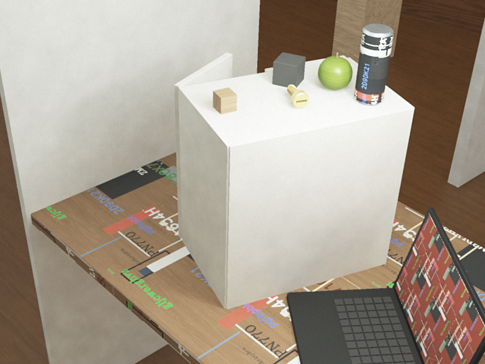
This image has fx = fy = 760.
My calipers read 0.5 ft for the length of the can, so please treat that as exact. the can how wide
approximately 0.2 ft
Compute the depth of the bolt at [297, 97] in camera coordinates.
approximately 4.8 ft
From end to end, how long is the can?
0.5 ft
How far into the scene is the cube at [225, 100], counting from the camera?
approximately 4.7 ft
